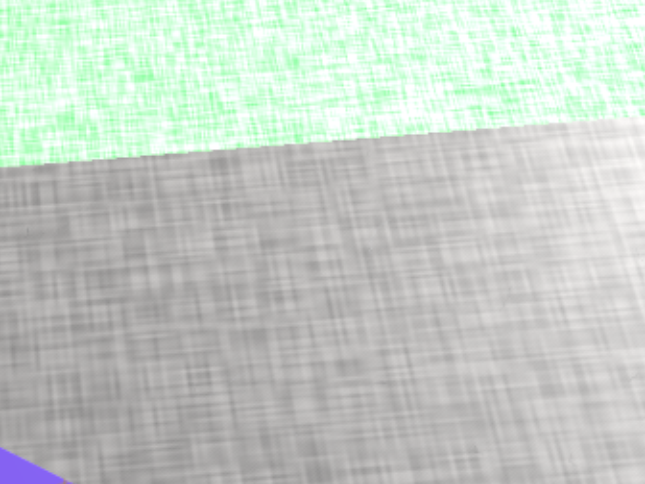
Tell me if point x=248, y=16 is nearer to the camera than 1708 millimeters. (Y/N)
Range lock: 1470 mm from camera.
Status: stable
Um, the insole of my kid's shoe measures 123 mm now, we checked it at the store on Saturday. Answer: Y
